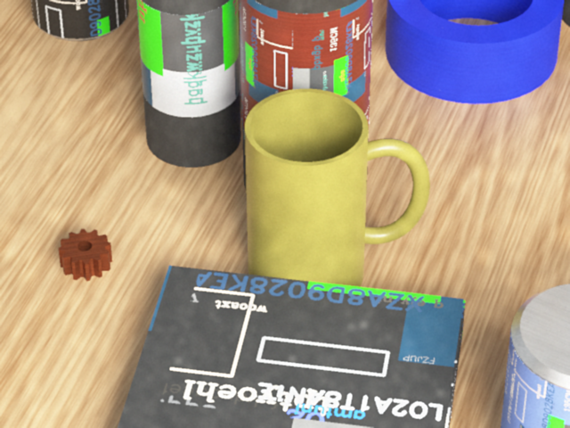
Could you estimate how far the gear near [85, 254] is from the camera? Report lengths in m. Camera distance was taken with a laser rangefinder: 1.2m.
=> 1.2m
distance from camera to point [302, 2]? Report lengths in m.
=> 1.133m
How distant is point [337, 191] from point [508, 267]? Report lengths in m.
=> 0.152m
